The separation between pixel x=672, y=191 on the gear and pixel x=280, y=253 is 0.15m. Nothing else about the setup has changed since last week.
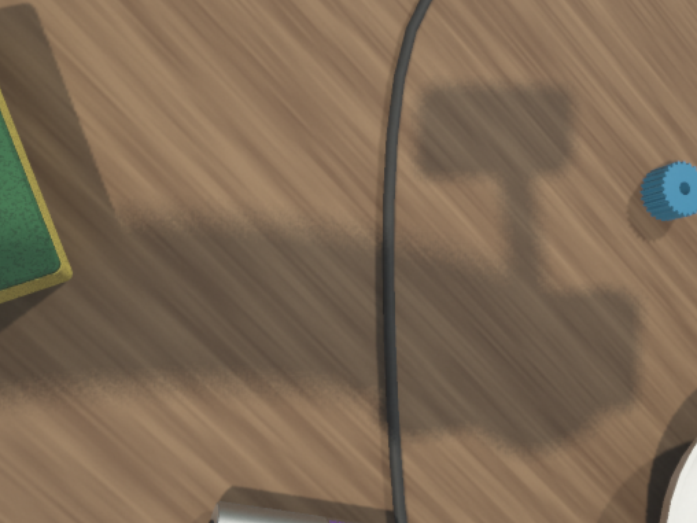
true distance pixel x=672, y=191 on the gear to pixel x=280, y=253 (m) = 0.15
